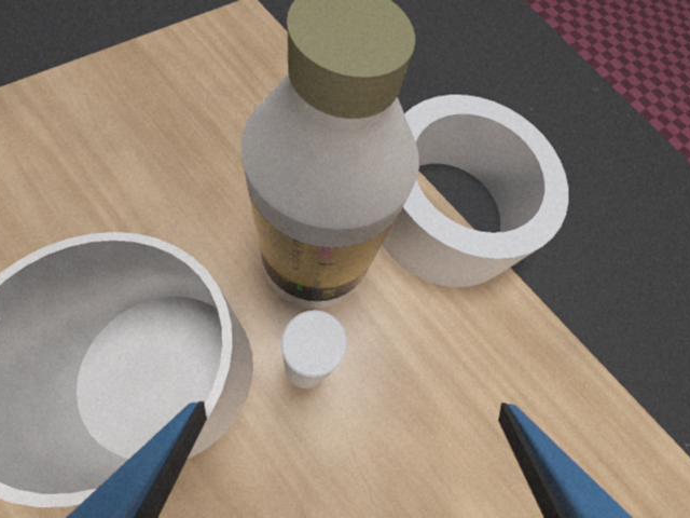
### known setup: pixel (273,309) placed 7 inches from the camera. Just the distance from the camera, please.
7 inches

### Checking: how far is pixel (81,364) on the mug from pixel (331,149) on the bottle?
5.6 inches

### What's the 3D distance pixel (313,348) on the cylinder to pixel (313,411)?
2.8 inches

